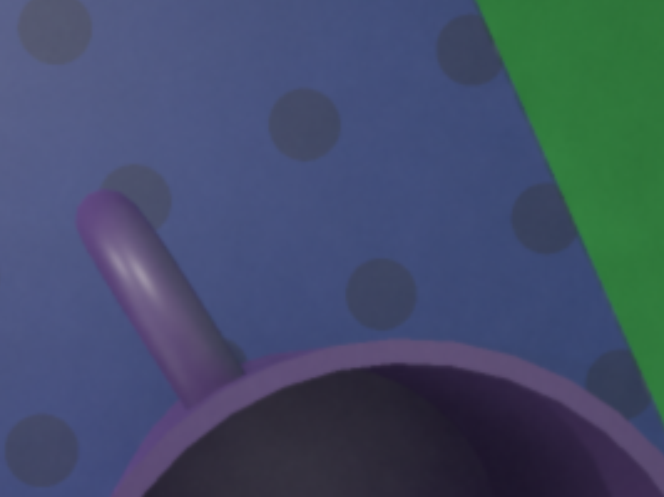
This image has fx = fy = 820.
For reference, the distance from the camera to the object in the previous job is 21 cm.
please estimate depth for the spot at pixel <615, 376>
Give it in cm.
19.1
